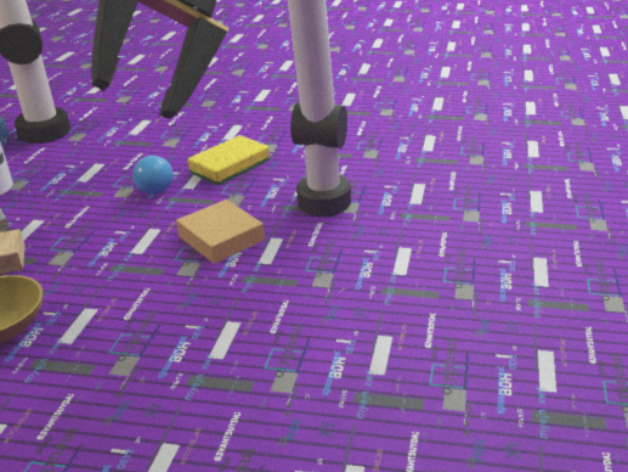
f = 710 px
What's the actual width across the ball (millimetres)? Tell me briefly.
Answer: roughly 54 mm
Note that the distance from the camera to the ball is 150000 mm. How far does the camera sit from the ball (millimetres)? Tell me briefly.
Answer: I think there's been a mix-up: it looks like 1030 mm, not 150000 mm.
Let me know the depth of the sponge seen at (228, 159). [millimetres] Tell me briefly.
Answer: I'd estimate 1102 mm.
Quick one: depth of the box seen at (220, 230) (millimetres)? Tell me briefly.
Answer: Roughly 925 mm.
